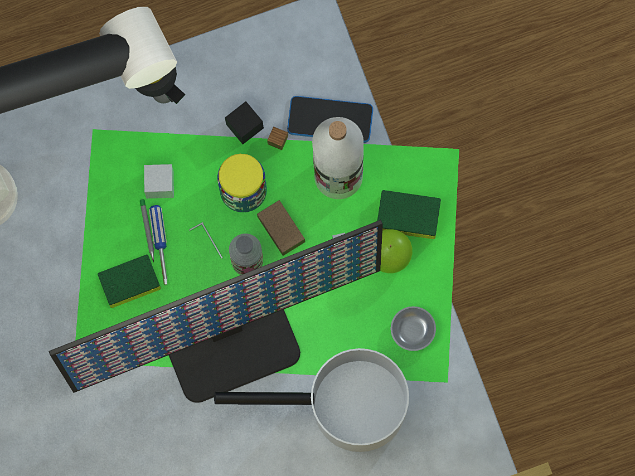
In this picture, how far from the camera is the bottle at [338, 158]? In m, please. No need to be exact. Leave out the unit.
4.4
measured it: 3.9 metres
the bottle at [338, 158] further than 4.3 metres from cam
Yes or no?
No.
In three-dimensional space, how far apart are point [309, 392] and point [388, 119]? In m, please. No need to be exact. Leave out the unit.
1.1
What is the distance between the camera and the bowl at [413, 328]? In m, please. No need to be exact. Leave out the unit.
4.1
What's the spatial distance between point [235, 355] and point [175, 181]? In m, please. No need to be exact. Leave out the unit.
0.3
